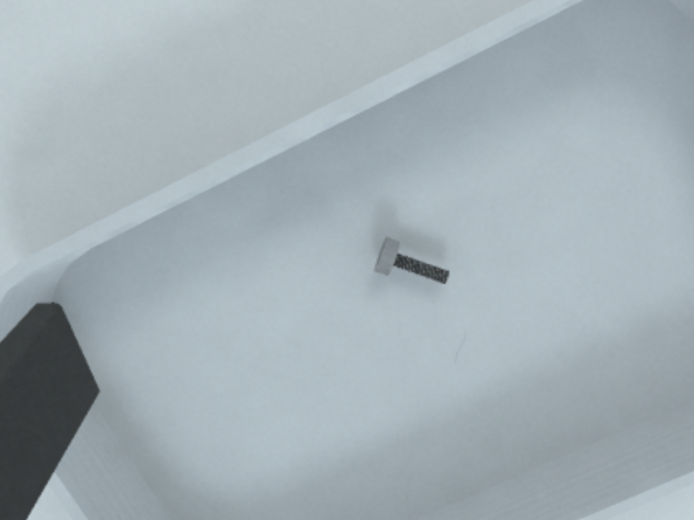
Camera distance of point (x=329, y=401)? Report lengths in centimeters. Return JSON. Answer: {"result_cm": 20.8}
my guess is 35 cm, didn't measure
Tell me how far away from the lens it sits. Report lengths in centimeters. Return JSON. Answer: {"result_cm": 20.8}
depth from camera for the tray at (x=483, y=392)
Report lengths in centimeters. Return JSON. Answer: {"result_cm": 20.4}
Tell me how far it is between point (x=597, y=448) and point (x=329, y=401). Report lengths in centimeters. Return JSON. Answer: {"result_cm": 9.8}
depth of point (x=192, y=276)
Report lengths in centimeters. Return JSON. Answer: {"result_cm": 20.1}
